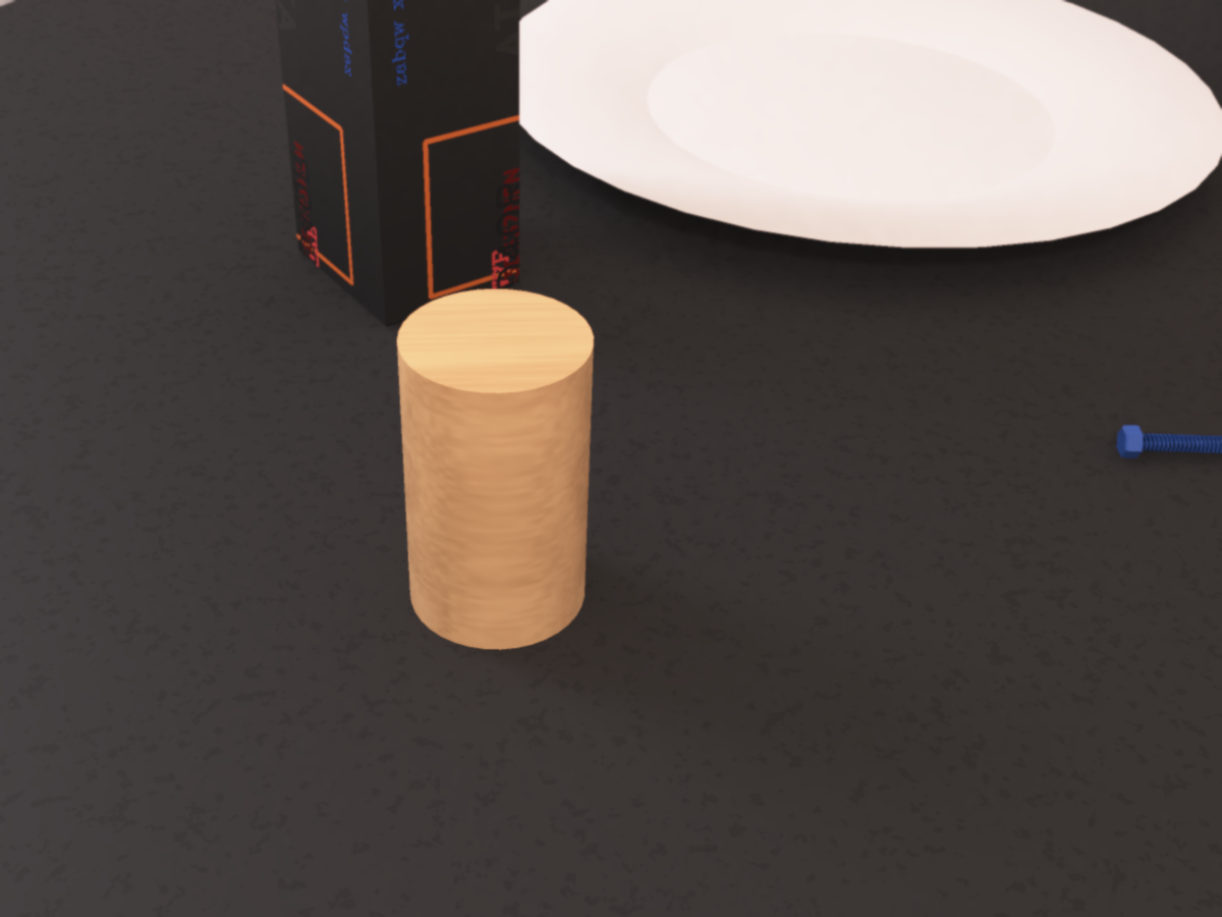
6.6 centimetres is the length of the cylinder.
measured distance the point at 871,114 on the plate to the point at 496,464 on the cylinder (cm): 26.5
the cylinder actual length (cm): 6.6
